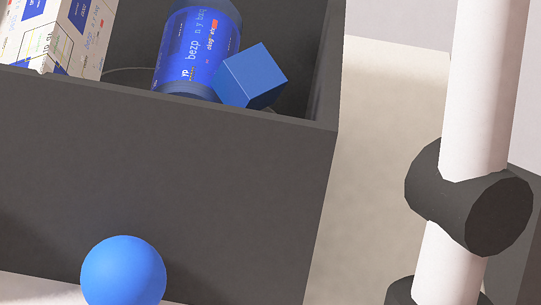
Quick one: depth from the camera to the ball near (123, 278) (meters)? 1.44 m
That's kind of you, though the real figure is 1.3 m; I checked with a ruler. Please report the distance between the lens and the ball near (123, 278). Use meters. 1.3 m
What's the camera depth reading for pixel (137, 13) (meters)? 1.66 m
